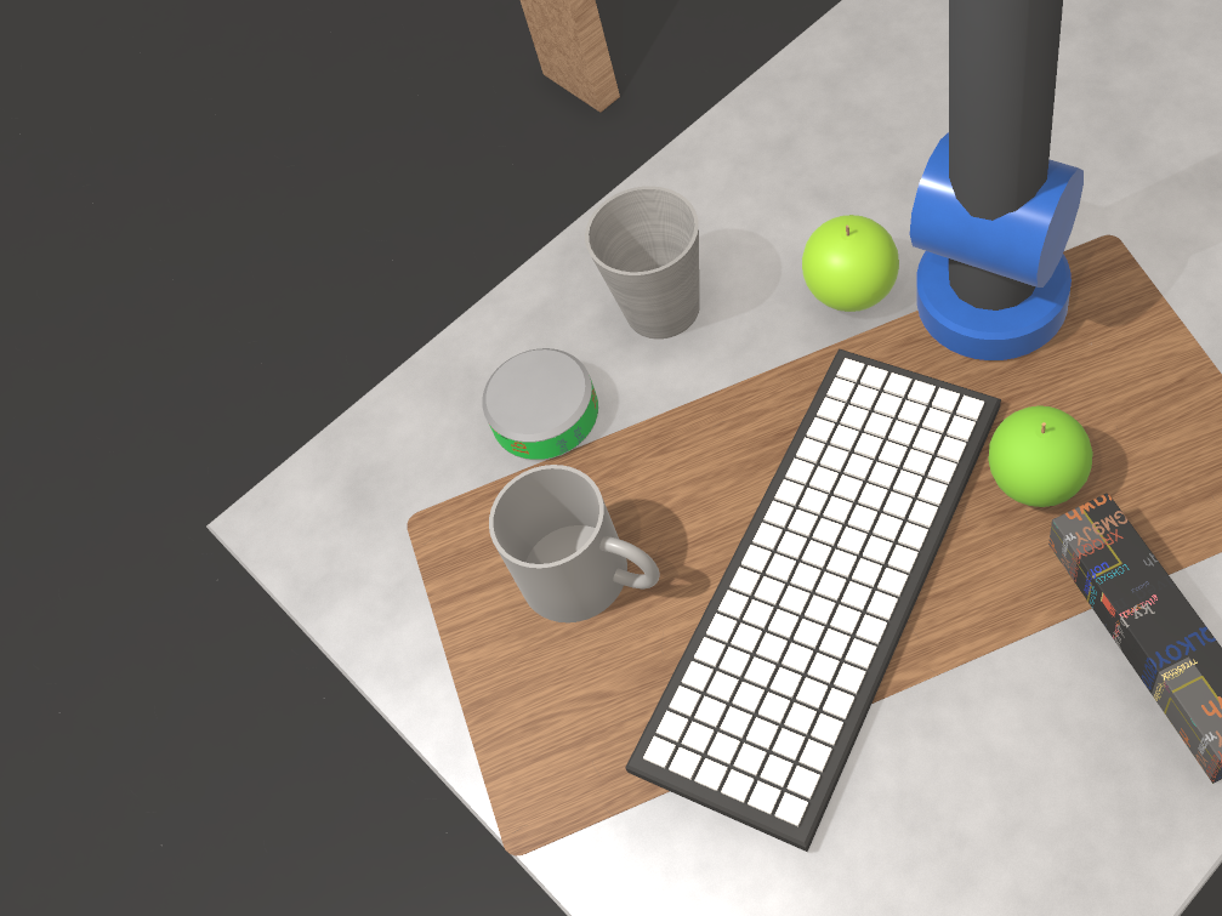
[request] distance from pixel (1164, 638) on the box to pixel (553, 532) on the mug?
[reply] It comes to 432mm.
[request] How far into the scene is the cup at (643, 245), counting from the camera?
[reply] 1132mm or so.
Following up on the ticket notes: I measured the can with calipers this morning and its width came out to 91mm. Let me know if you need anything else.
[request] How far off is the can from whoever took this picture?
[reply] The camera is 1177mm from the can.
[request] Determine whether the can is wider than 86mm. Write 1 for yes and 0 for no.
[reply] 1
